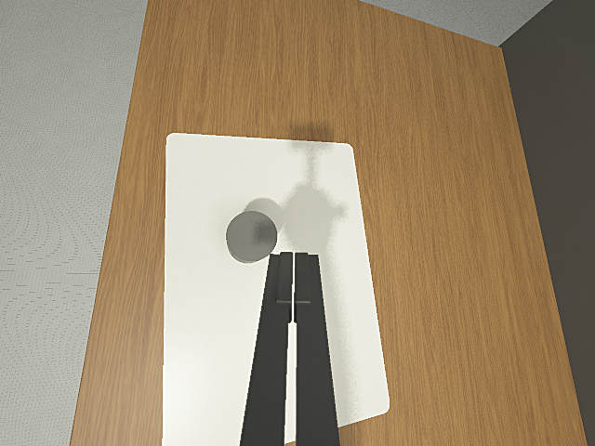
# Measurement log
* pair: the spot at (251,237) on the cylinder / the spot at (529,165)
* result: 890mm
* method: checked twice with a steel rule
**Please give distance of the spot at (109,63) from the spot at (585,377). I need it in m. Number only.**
2.685

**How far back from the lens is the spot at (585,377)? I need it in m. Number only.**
0.585

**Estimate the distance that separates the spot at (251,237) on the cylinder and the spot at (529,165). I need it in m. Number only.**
0.89

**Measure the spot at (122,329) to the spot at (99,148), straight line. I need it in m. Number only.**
1.594

